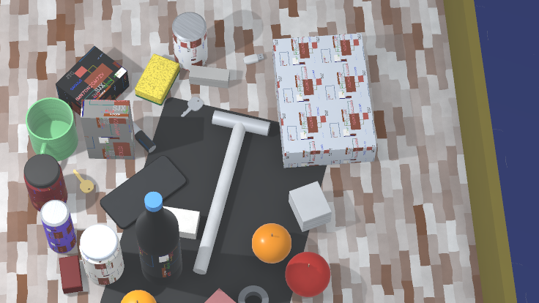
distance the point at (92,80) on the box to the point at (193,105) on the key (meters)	0.2
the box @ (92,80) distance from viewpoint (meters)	2.9
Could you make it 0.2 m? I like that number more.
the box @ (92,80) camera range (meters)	2.9
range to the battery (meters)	2.9
